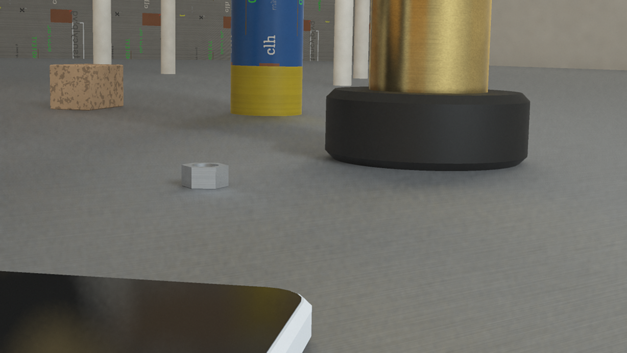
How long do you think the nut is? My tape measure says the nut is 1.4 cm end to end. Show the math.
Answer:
Real size = 1.4 cm (given)
No estimate is needed, so the answer is 1.4 cm.
